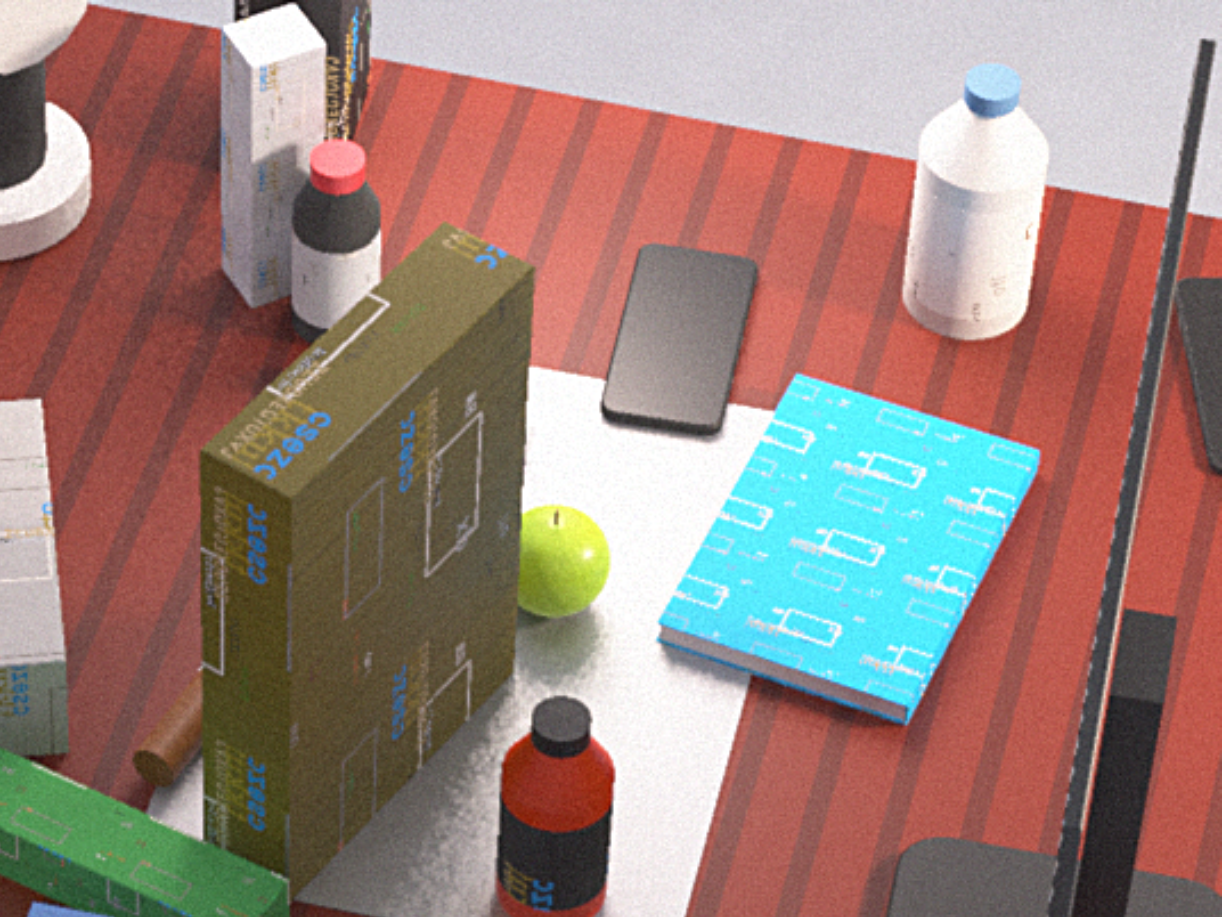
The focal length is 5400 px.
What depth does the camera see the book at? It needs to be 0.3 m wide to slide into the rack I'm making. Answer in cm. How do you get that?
Physical size ≈ 14.4 cm
Edges: (733, 488), (964, 606)
Size in the image = sqrt((964 - 733)^2 + (606 - 488)^2) = 259 px
Distance = focal length * physical size / size in the image = 5400 * 14.4 / 259 = 300.2 cm
